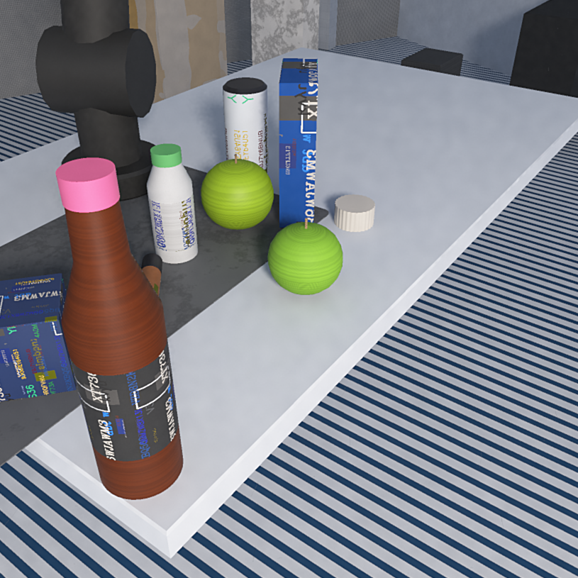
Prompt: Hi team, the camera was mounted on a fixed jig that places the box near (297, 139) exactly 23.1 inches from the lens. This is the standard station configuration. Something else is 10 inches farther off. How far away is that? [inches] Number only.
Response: 33.1

